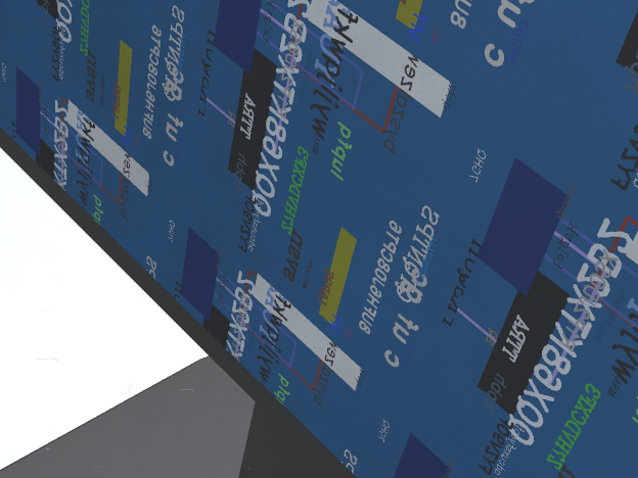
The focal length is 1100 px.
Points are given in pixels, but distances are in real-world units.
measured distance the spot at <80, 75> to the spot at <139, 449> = 7 in.
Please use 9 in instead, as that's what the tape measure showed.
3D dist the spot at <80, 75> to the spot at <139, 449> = 9 in.
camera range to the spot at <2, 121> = 21 in.
